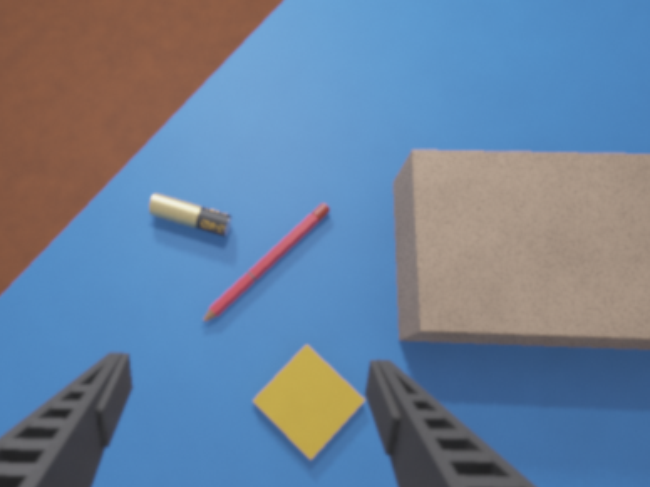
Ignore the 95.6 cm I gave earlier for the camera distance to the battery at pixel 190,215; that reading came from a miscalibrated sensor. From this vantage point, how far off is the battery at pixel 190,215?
34.4 cm
